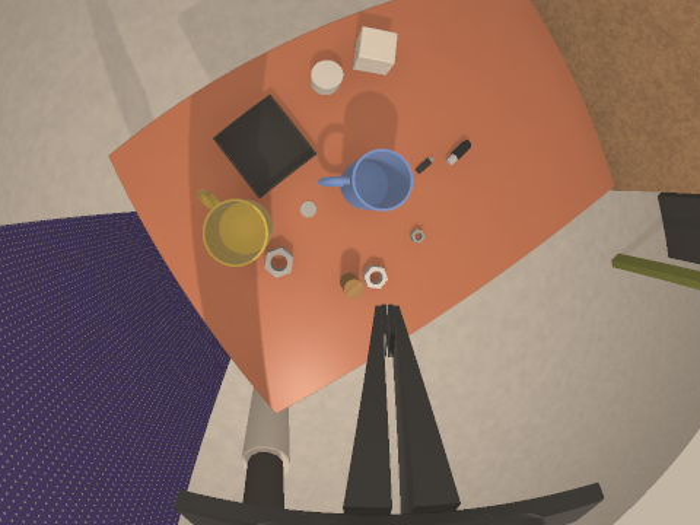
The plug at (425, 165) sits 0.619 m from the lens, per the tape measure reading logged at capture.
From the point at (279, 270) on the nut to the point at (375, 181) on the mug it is 0.234 m.
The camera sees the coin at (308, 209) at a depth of 0.604 m.
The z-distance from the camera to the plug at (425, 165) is 0.619 m.
